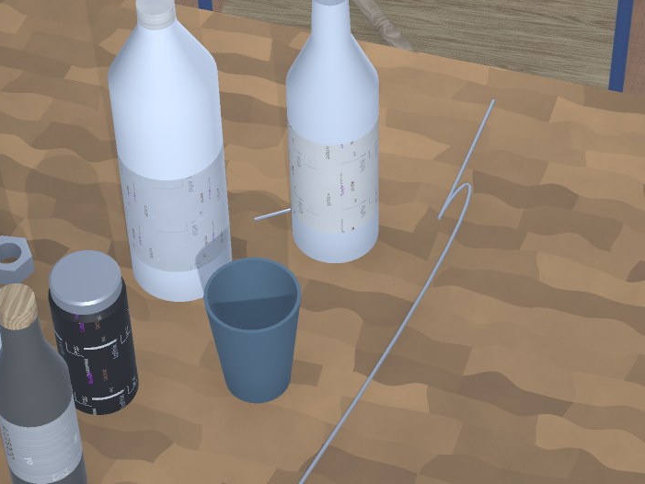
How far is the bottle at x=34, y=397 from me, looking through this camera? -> About 1.56 meters
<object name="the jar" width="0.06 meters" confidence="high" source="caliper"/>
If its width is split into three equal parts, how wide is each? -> 0.02 meters
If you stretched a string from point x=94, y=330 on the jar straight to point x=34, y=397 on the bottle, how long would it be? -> About 0.1 meters
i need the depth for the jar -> About 1.62 meters
